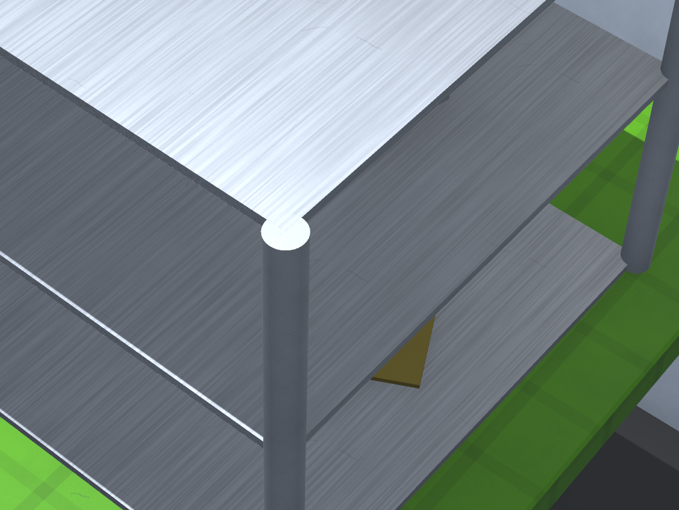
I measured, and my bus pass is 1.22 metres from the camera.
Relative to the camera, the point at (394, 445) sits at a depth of 0.97 metres.
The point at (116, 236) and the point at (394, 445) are 0.2 metres apart.
